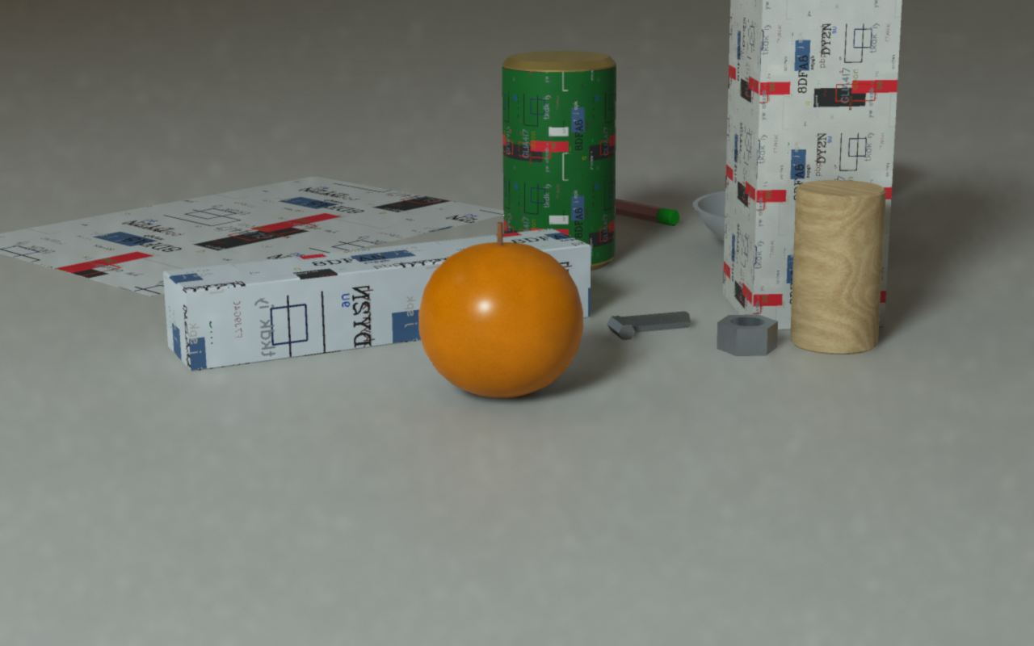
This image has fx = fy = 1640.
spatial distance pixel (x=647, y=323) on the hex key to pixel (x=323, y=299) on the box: 16.4 centimetres
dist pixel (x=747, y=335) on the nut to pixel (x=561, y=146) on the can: 19.6 centimetres
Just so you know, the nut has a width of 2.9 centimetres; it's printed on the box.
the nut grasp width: 2.9 centimetres
